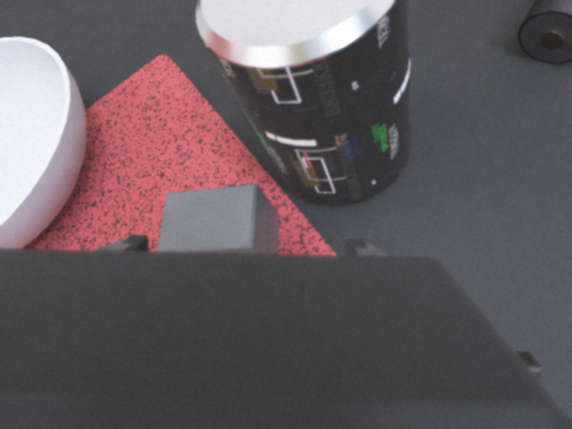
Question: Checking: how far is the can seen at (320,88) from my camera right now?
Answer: Around 14.1 cm.

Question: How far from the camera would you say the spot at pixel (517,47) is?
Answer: Somewhere near 23.5 cm.

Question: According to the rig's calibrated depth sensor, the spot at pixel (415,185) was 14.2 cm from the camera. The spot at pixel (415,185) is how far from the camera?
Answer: Using the given value, 14.2 cm.

